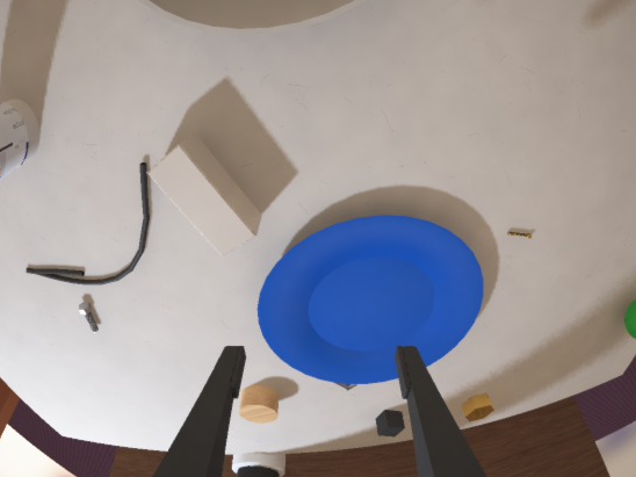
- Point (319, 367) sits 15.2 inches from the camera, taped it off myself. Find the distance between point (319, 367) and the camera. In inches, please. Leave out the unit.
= 15.2
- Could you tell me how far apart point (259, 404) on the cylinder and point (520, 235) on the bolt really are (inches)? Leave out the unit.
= 14.5
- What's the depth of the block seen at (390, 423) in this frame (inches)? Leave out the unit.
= 17.9
